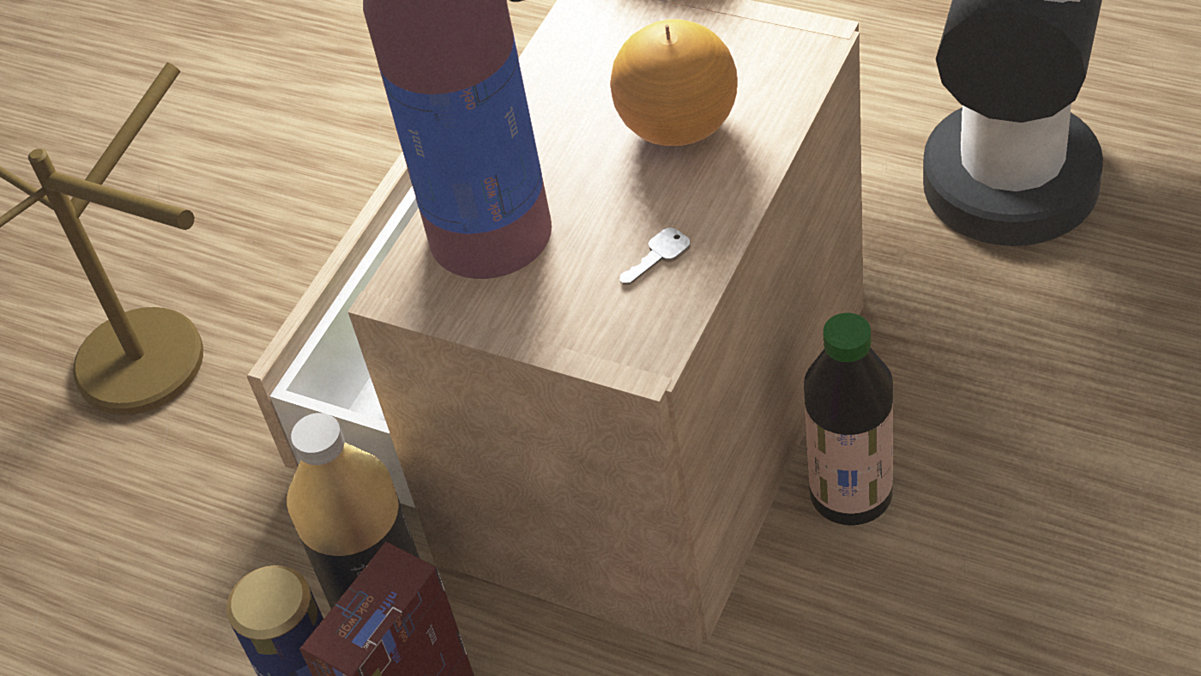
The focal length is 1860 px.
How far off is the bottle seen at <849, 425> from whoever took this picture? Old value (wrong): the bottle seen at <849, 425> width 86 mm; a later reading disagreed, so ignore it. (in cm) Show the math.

Physical span ≈ 5.6 cm
Edge pixels: (805, 418), (892, 418)
Apparent span = 892 - 805 = 87 px
Distance from the camera = focal length · physical span / apparent span = 1860 · 5.6 / 87 = 119.7 cm
